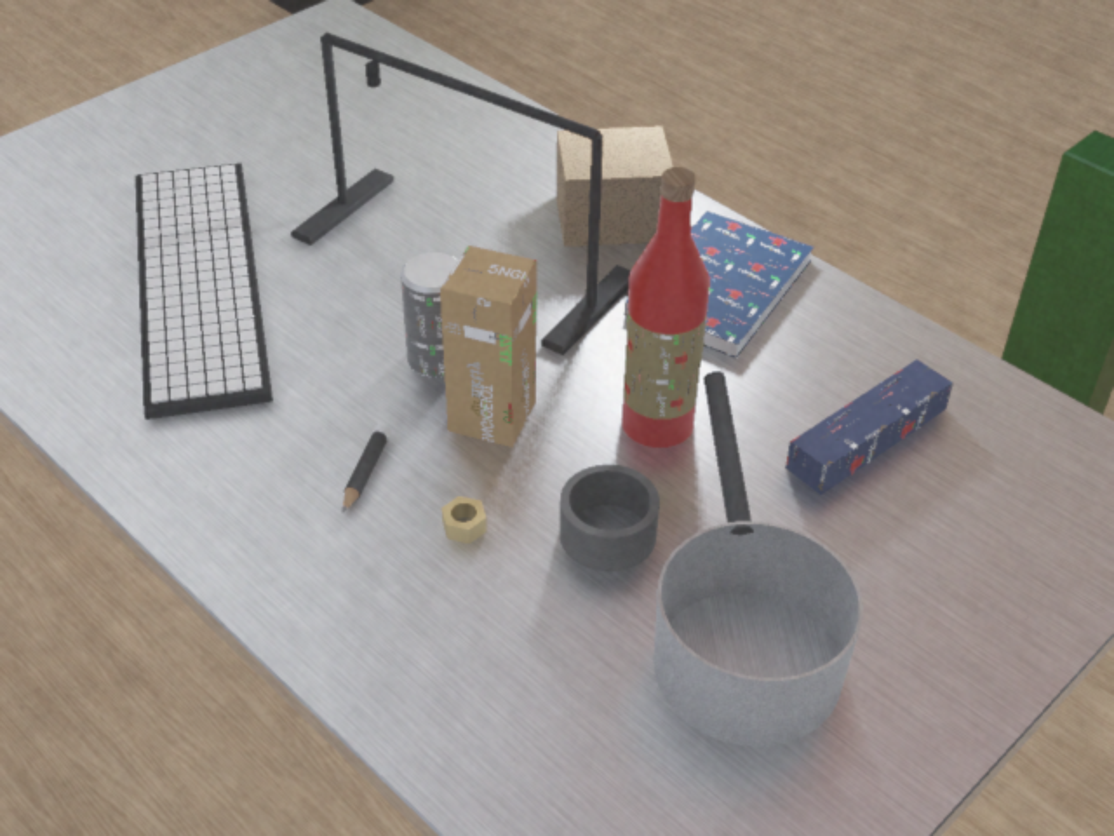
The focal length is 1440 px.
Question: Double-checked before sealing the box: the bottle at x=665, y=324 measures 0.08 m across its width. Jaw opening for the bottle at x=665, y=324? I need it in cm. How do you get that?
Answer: Real size = 8.0 cm (as stated)
Answer: 8.0 cm
